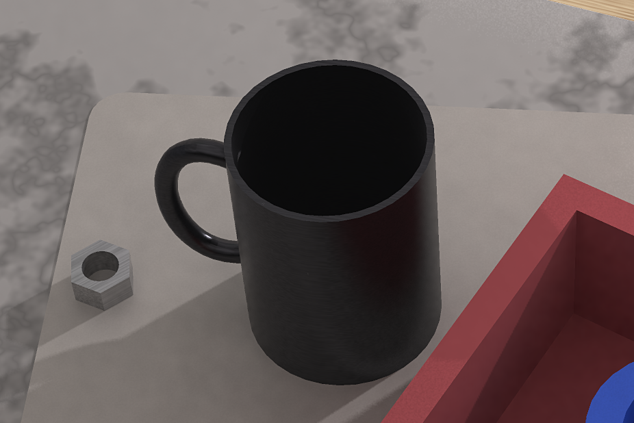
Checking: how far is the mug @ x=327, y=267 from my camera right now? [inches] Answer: 38.2
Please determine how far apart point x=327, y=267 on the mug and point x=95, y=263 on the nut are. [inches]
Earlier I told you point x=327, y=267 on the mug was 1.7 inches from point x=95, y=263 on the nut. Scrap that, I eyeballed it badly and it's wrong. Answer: 5.8
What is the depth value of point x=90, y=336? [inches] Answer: 41.8
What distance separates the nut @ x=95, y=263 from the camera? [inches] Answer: 42.4
